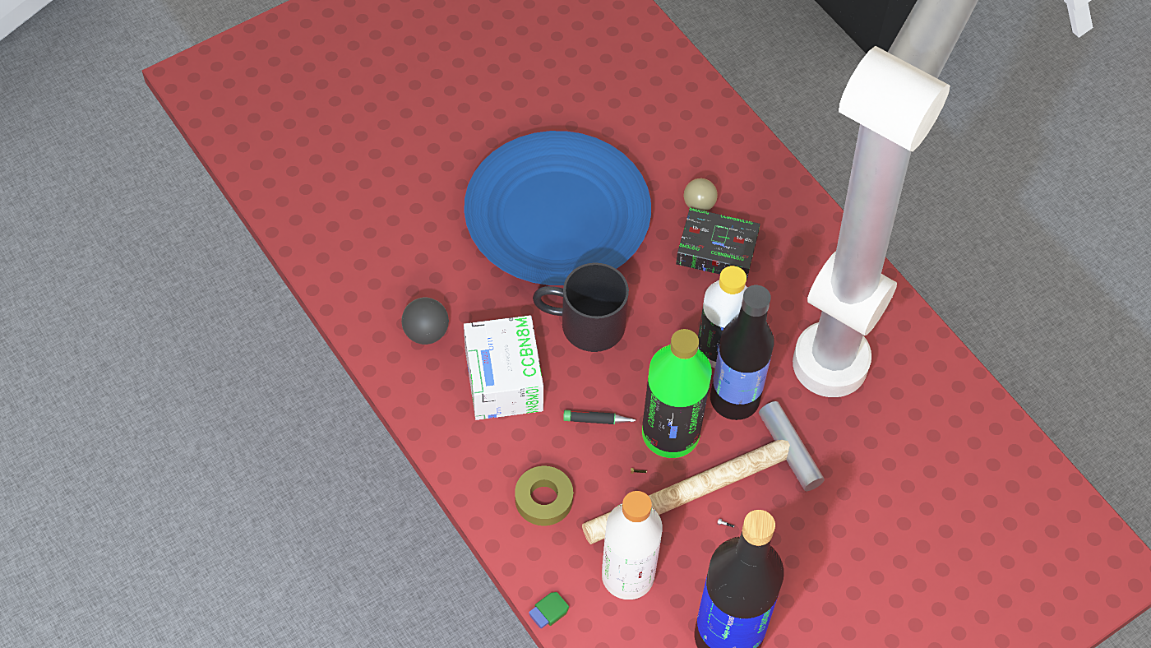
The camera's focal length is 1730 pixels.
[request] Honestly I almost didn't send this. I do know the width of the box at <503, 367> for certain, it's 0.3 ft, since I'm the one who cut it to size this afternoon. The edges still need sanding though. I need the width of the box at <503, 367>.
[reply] 0.3 ft
